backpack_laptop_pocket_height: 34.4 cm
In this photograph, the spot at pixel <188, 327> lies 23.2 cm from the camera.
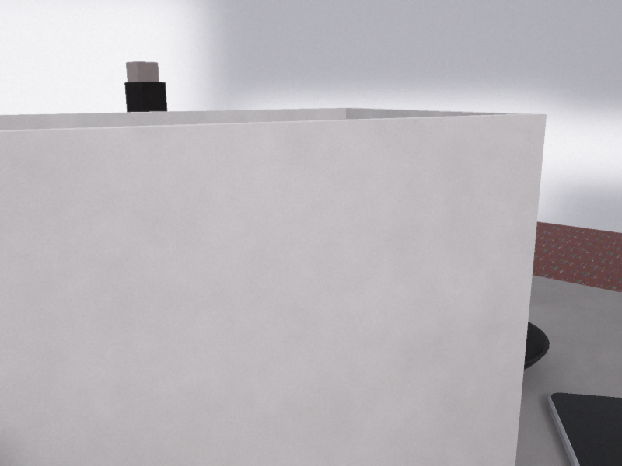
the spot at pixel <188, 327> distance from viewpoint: 23.2 cm
